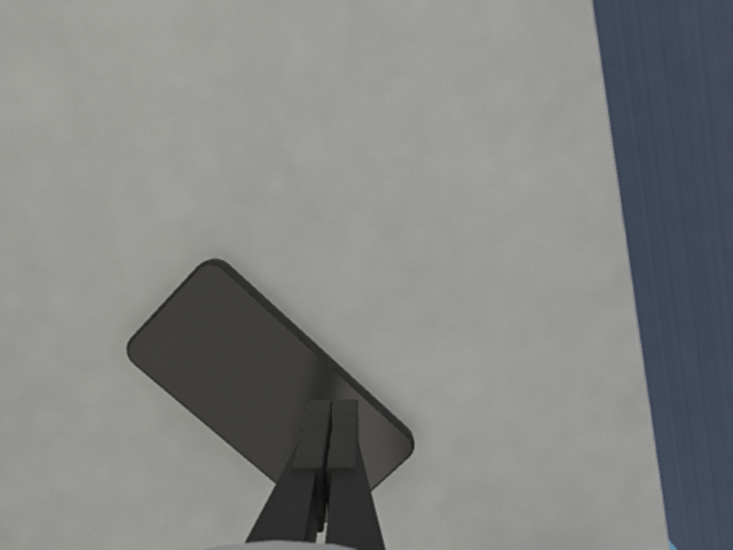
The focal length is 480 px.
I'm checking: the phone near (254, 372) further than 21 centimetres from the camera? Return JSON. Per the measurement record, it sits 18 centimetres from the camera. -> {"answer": false}
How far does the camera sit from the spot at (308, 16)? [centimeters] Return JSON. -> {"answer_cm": 16}
